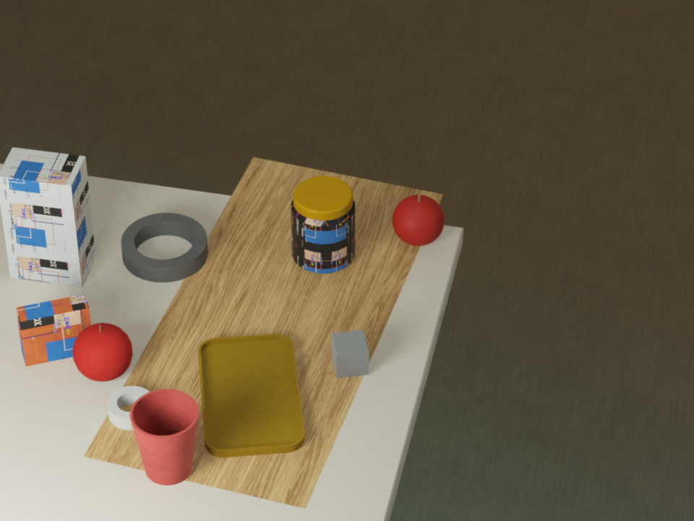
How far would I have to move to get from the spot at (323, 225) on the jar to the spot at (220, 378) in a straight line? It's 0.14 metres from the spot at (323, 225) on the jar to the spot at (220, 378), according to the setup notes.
0.14 metres
